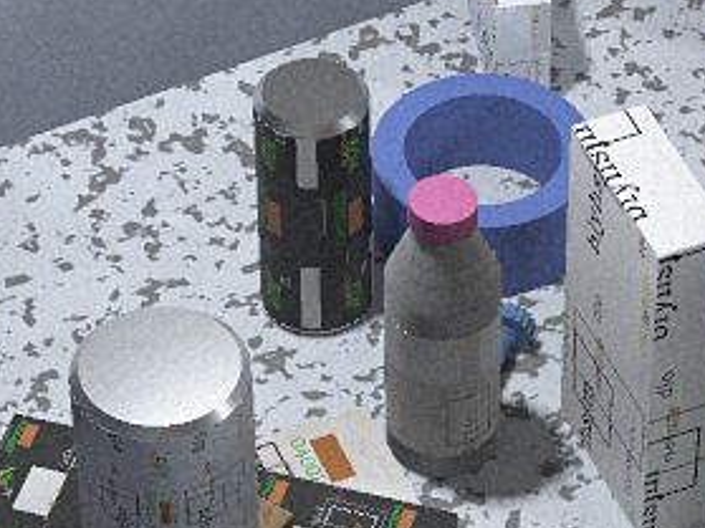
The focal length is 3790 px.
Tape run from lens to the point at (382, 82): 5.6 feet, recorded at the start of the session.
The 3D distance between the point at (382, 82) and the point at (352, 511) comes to 0.9 feet.
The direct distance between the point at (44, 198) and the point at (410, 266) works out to 0.8 feet.
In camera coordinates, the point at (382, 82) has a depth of 5.6 feet.
